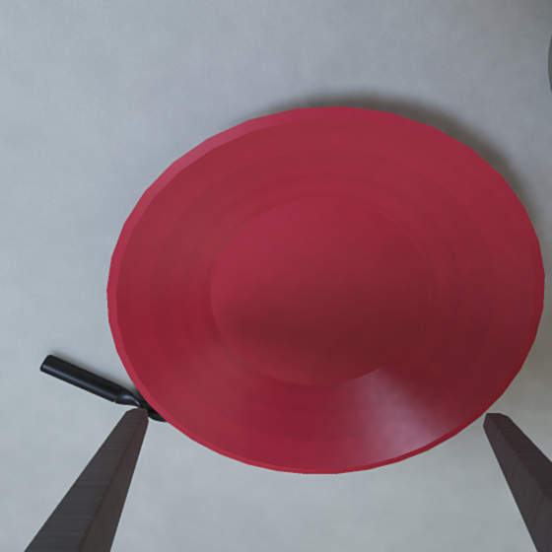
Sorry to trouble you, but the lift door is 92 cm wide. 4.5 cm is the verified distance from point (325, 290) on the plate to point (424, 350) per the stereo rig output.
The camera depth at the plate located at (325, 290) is 16.7 cm.
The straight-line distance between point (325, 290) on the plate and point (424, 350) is 4.5 cm.
